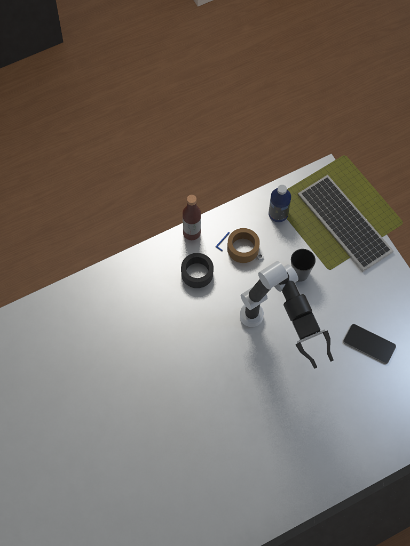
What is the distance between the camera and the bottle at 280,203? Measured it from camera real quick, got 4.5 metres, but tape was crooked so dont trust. 3.42 metres
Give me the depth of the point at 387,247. 3.47 metres
